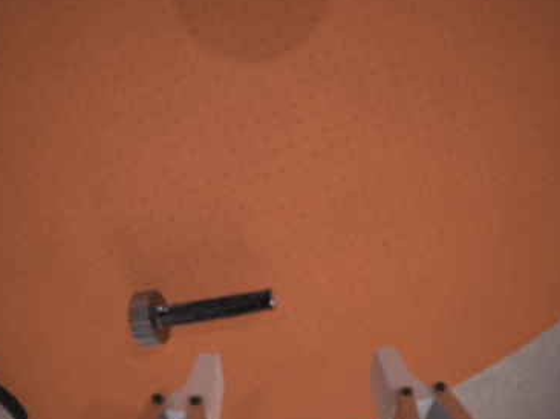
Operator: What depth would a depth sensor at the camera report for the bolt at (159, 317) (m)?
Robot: 0.202 m
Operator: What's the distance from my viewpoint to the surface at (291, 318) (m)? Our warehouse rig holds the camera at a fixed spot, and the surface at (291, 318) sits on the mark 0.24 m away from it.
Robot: 0.24 m
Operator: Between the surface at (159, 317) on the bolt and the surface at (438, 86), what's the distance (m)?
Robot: 0.241 m
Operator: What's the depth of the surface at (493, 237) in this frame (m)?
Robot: 0.231 m
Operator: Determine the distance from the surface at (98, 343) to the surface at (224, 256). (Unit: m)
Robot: 0.144 m
